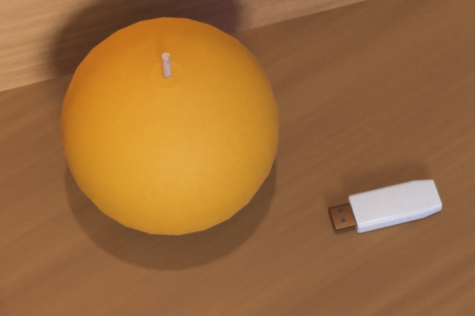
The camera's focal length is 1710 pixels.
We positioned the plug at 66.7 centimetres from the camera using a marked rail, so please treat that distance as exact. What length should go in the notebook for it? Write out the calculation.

Depth = 66.7 cm (your figure)
Edge pixels: (330, 219), (437, 194)
Size in the image = sqrt((437 - 330)^2 + (219 - 194)^2) = 110 px
Real size = depth * size in the image / focal length = 66.7 * 110 / 1710 = 4.3 cm
